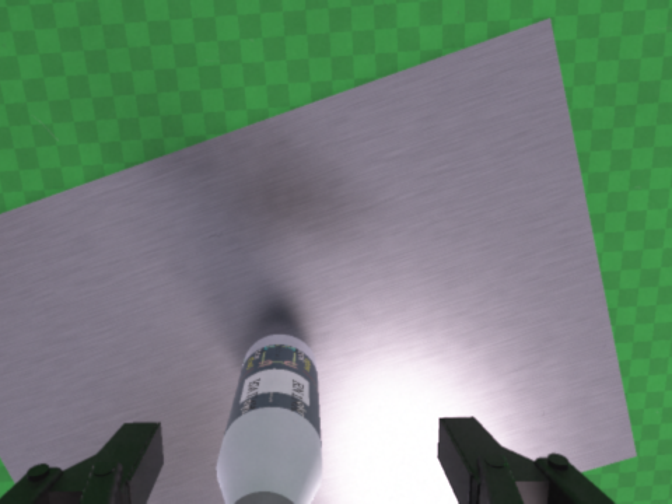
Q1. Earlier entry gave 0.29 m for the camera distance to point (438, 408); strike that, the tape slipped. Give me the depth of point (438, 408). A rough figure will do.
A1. 0.32 m

